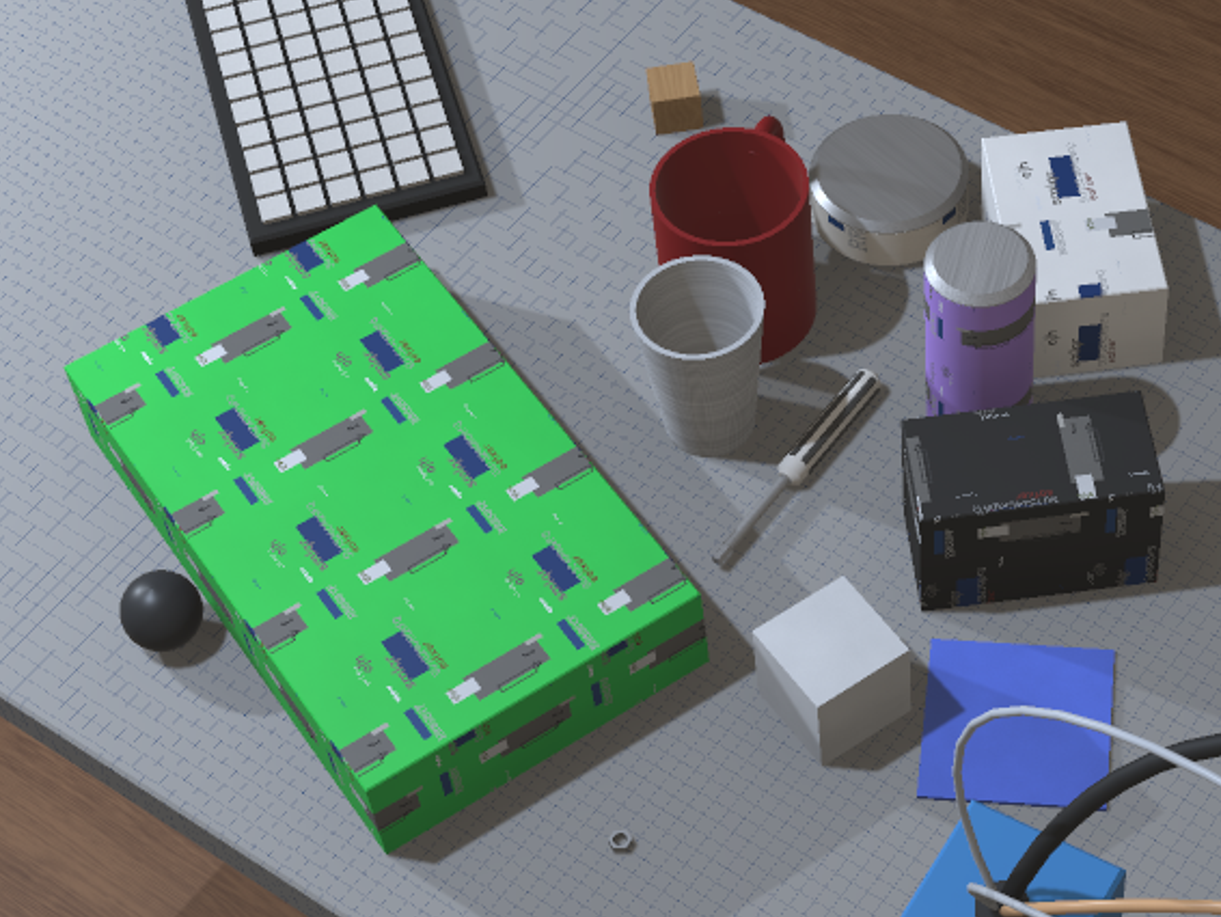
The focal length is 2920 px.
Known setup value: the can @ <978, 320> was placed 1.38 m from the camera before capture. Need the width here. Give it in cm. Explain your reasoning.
Depth = 138.0 cm, as given
Edge pixels: (926, 319), (1034, 319)
Apparent size = 1034 - 926 = 108 px
Actual size = depth · apparent size / focal length = 138.0 · 108 / 2920 = 5.1 cm
